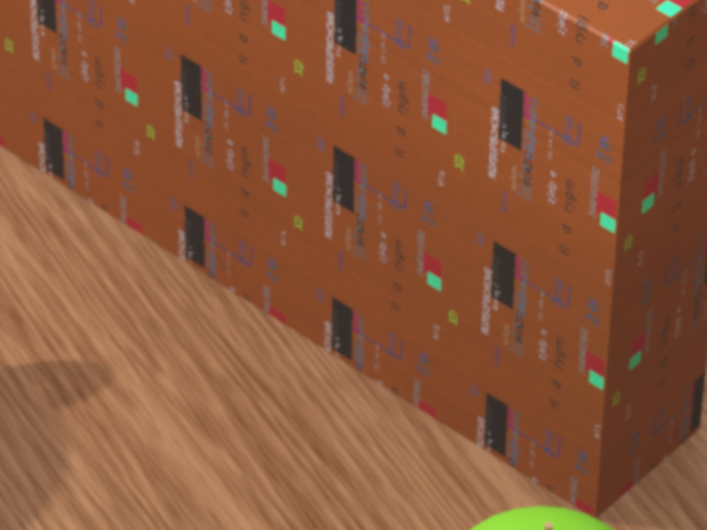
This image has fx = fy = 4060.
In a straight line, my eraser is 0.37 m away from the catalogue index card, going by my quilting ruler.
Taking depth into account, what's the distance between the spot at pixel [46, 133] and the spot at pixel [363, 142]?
0.16 m
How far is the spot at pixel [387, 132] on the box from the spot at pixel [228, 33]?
0.07 m
